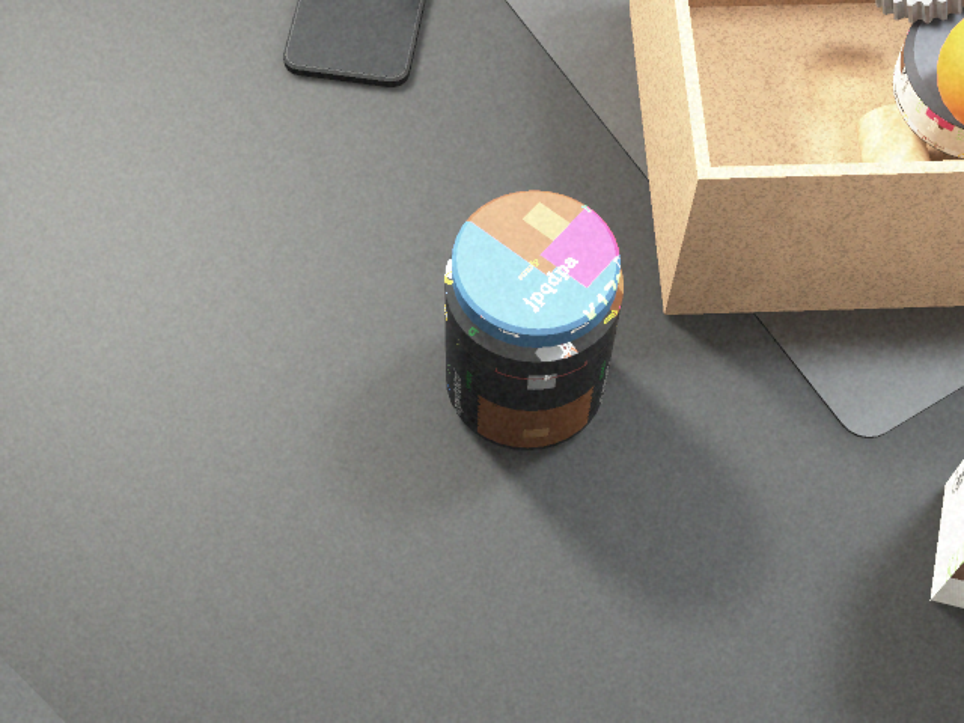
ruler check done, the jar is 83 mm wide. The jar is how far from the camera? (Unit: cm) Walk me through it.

True size = 8.3 cm (from the question)
Opposite edges: (445, 320), (618, 320)
Size in the image = 618 - 445 = 173 px
Focal length ≈ 1520 px
Depth = focal length · true size / size in the image = 1520 · 8.3 / 173 = 72.9 cm
